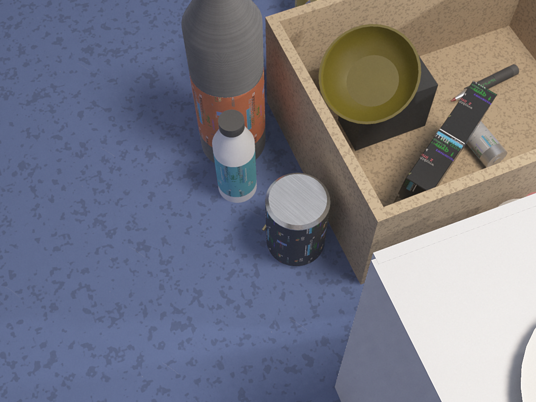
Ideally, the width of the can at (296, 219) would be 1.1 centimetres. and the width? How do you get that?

Distance from the camera ≈ 80.1 cm
Endpoints: (265, 219), (327, 219)
Size in pixels = 327 − 265 = 62 px
Focal length ≈ 710 px
Real size = distance from the camera × size in pixels / focal length = 80.1 × 62 / 710 = 7.0 cm
